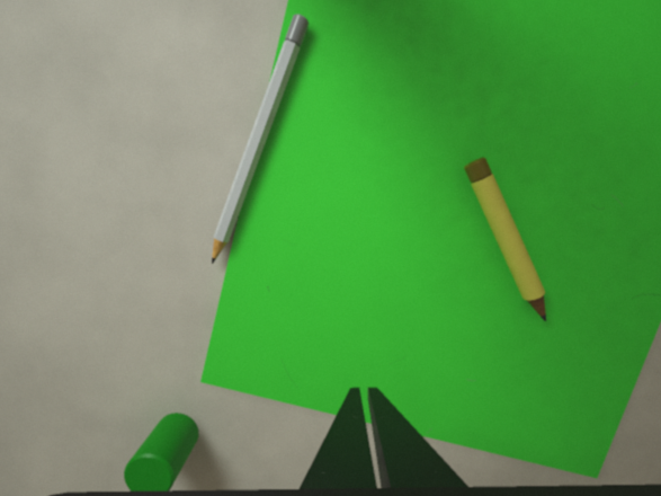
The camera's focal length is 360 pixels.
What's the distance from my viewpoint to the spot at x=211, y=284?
about 22.4 cm
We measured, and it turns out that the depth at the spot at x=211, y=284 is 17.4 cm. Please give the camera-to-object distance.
17.4 cm
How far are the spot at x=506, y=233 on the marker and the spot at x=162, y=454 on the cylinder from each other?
about 17.8 cm
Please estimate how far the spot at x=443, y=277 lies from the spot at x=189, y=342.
about 12.8 cm
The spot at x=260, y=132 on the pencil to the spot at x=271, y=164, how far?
about 1.5 cm
